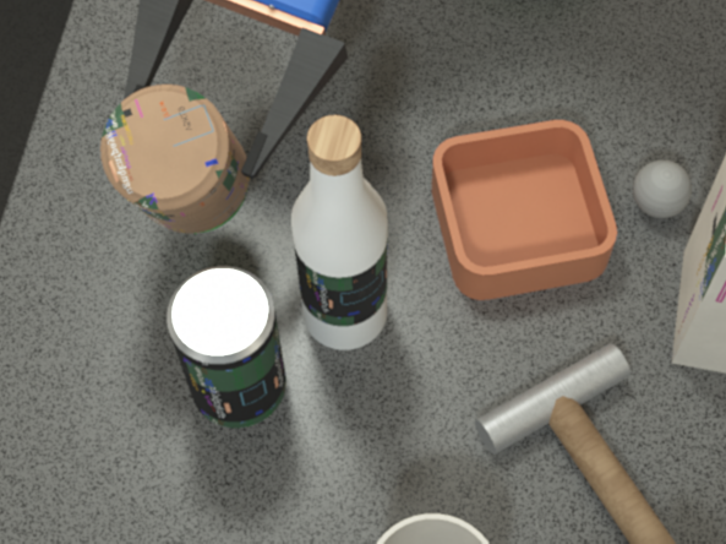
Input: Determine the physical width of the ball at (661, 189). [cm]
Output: Approx. 4.1 cm.
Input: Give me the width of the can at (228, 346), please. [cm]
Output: Approx. 6.5 cm.
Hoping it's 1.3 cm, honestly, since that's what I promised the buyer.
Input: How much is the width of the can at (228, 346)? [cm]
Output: Approx. 6.5 cm.
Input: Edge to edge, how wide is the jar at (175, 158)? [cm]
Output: Approx. 7.5 cm.
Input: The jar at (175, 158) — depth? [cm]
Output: Approx. 80.3 cm.
